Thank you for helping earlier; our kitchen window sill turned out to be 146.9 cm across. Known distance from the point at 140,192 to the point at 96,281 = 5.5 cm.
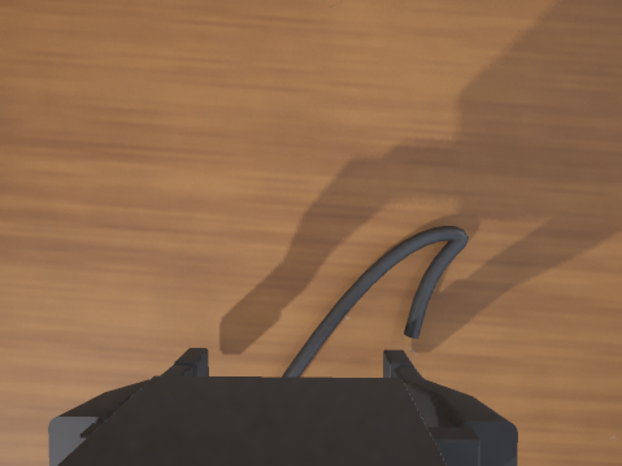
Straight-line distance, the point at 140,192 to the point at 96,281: 5.5 cm.
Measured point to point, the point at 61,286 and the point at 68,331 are 2.6 cm apart.
